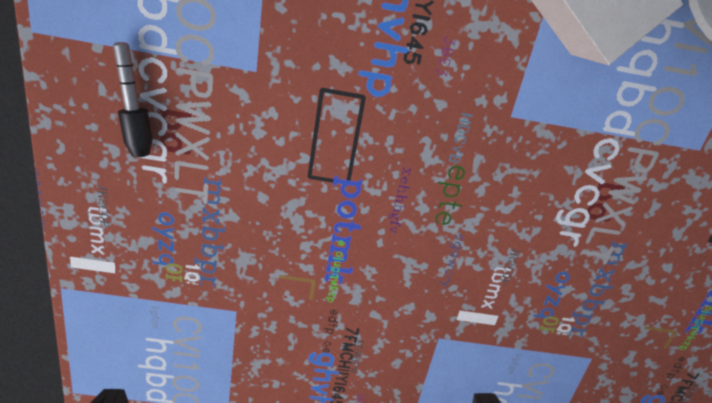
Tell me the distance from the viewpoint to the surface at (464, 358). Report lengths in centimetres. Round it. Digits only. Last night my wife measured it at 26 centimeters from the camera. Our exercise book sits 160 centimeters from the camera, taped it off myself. 26
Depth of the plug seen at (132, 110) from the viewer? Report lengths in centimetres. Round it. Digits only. 19
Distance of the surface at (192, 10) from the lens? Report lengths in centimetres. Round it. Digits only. 18
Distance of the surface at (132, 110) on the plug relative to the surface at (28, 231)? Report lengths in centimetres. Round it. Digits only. 104
